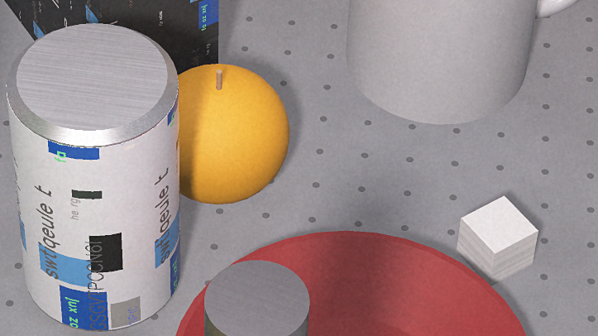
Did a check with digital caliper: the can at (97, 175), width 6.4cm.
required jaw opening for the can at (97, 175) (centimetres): 6.4
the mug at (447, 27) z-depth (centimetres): 90.2
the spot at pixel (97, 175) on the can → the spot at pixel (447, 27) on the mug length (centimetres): 19.5
